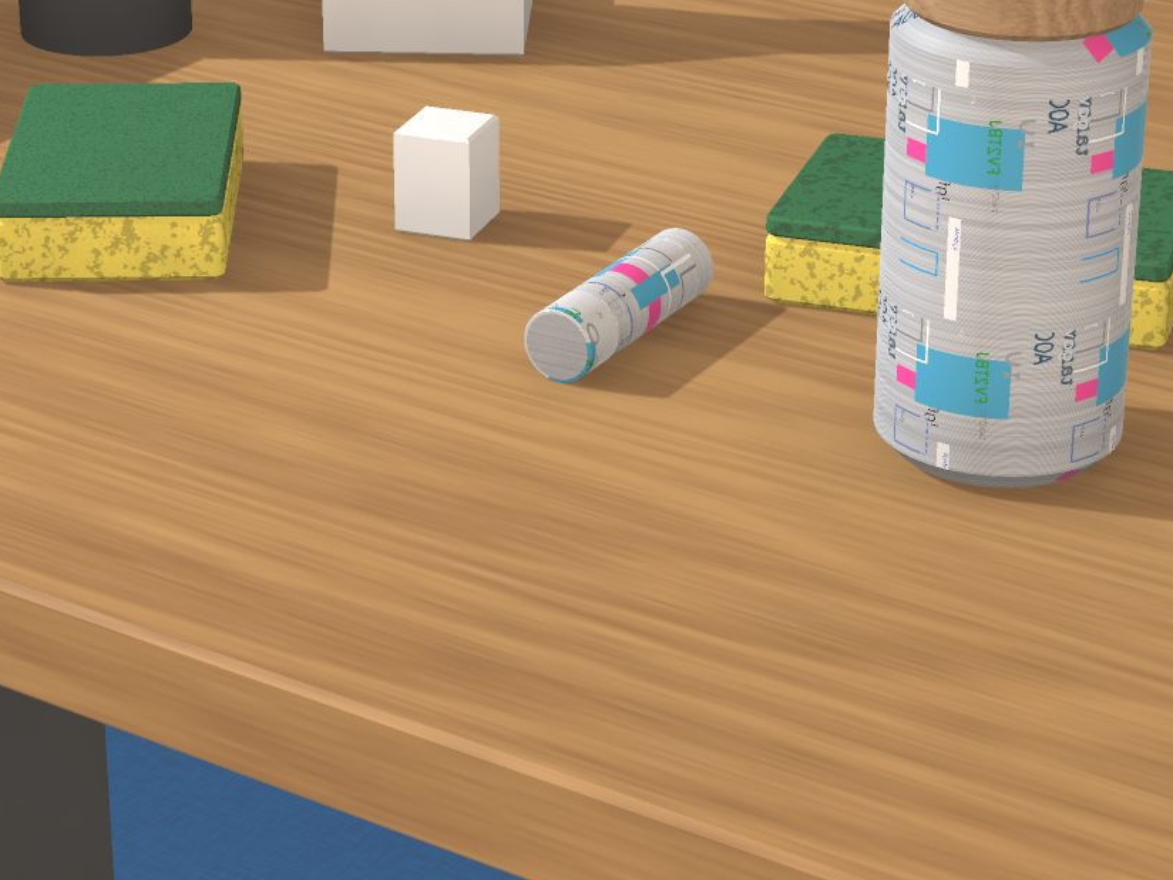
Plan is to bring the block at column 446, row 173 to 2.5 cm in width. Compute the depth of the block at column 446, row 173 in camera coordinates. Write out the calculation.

Real size ≈ 3.2 cm
Edges: (395, 173), (498, 173)
Size in the image = 498 - 395 = 103 px
Focal length ≈ 3360 px
Distance = focal length · real size / size in the image = 3360 · 3.2 / 103 = 104.4 cm
